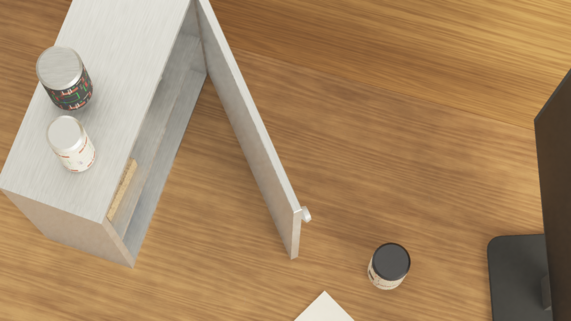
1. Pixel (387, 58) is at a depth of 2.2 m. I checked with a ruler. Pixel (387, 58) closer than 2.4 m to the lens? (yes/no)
Yes.
